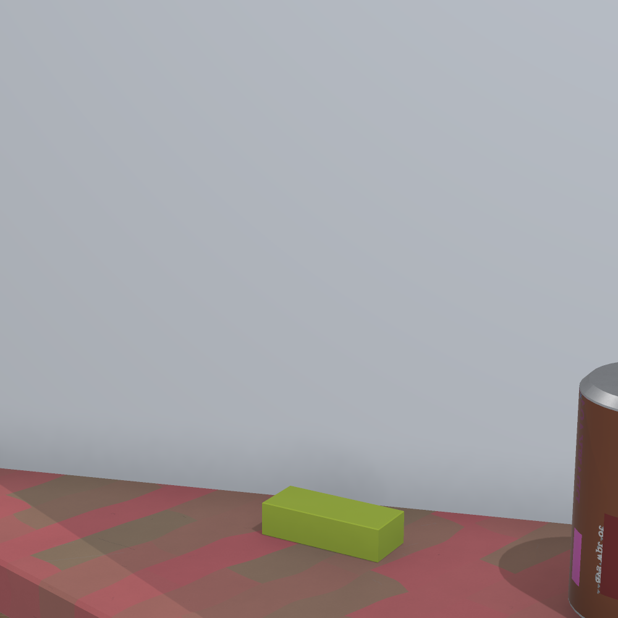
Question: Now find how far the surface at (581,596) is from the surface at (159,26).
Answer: 35.4 centimetres

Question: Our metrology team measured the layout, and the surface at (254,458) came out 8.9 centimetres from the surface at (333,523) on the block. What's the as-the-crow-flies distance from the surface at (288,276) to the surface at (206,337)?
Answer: 5.8 centimetres

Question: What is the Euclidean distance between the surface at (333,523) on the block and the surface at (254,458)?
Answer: 8.9 centimetres

